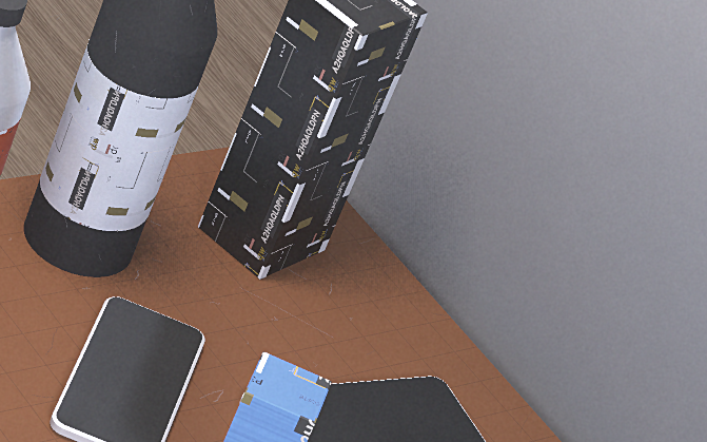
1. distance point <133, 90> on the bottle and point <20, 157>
Approx. 1.3 m.
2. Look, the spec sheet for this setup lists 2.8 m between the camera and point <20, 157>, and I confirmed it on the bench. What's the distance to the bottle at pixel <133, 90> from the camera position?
Approx. 1.6 m.
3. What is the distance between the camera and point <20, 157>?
2.8 m.
